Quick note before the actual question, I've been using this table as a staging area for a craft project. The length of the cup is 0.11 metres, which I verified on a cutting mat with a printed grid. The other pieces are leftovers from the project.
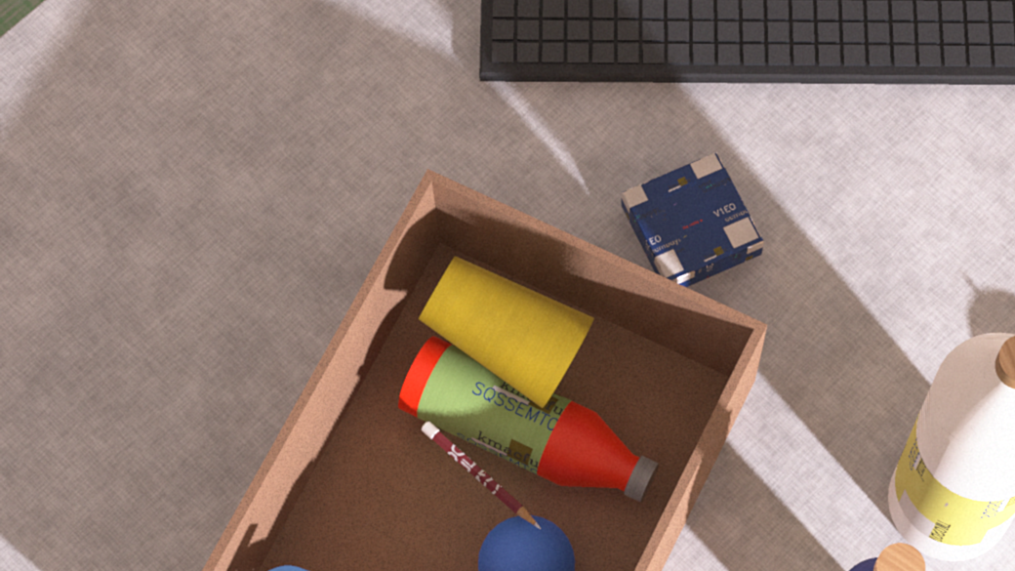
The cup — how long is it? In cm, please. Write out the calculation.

Real size = 11.0 cm (from the question)
There's nothing to calculate: the length is 11.0 cm.
